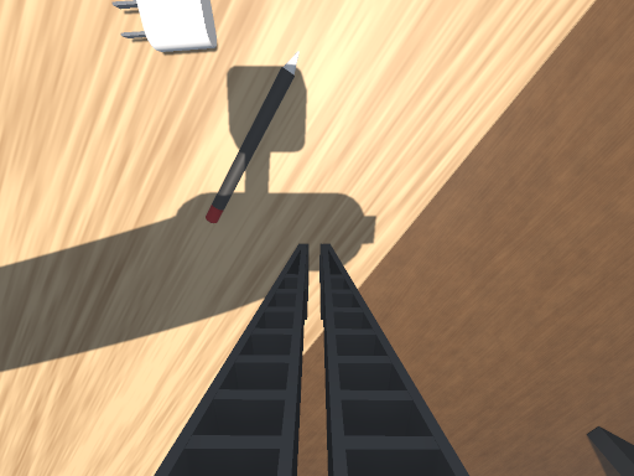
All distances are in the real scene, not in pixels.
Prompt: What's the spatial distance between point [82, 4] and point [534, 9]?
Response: 245 mm

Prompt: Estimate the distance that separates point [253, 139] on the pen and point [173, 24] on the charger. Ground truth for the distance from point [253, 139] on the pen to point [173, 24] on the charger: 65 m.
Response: That 65 m doesn't fit this picture. I'd estimate 65 mm.

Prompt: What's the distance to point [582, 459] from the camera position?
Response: 1426 mm

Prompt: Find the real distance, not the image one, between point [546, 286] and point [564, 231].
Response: 201 mm

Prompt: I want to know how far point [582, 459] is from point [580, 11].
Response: 2032 mm

